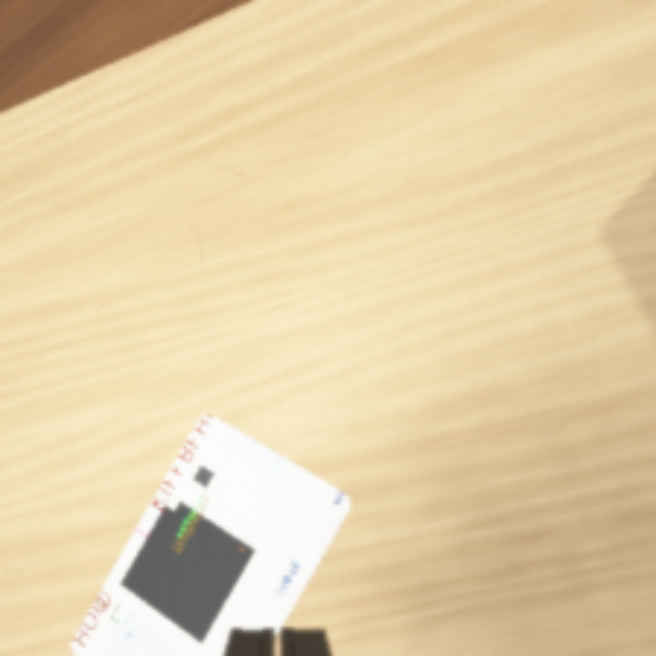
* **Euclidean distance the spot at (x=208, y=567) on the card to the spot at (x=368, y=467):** 5.6 centimetres.
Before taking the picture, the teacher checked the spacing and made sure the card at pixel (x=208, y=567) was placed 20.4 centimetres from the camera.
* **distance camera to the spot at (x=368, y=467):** 20.6 centimetres.
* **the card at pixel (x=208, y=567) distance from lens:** 20.4 centimetres.
